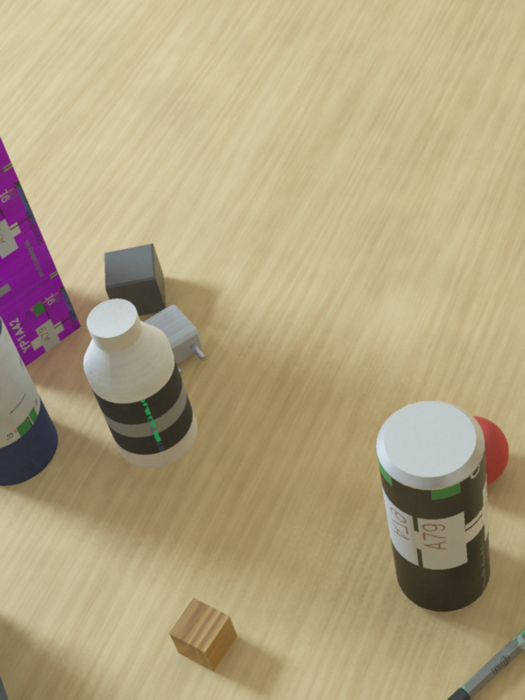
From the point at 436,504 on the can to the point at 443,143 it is 16.4 inches.
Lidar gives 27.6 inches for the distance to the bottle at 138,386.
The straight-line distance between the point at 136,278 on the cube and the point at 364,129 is 9.2 inches.
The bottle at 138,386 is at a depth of 27.6 inches.
